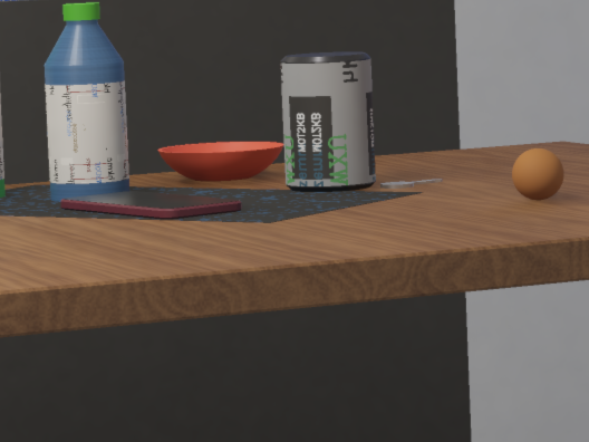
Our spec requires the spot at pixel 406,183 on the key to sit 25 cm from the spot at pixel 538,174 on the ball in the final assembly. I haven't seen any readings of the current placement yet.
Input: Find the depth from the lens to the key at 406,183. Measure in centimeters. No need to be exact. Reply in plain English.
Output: About 255 cm.
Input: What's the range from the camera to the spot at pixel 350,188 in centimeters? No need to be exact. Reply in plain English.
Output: That's 254 cm.
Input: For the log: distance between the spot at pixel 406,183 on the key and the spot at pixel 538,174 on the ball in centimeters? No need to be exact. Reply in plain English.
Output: Looks like 20 cm.
